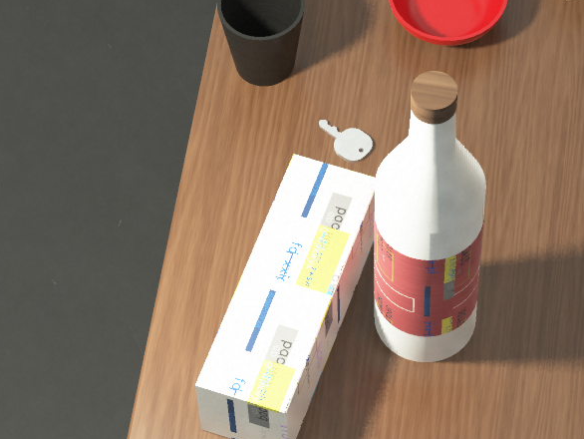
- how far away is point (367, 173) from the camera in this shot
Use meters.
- 1.8 metres
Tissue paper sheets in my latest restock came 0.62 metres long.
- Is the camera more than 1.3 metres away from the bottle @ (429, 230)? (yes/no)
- yes
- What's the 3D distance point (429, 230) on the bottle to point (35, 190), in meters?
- 1.1 metres
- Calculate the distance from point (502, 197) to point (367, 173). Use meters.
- 0.1 metres
